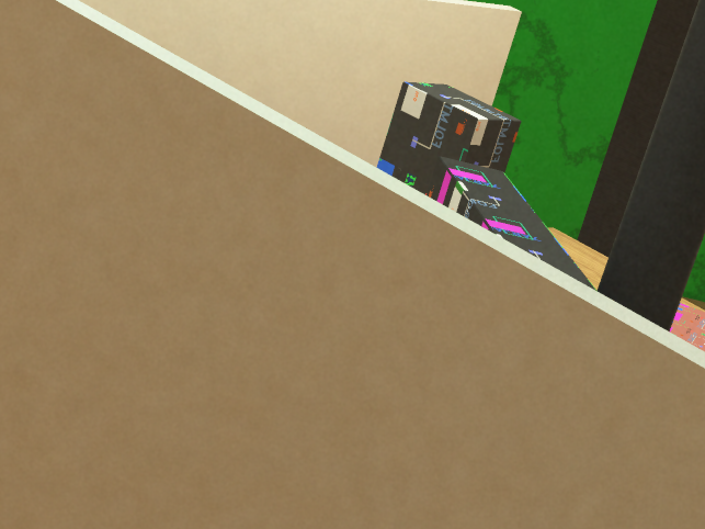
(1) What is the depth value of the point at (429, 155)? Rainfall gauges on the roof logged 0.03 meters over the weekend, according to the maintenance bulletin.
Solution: Looks like 2.36 meters.
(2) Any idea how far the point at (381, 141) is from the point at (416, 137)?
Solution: It's about 0.37 meters.
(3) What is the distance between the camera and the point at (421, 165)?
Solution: Roughly 2.36 meters.
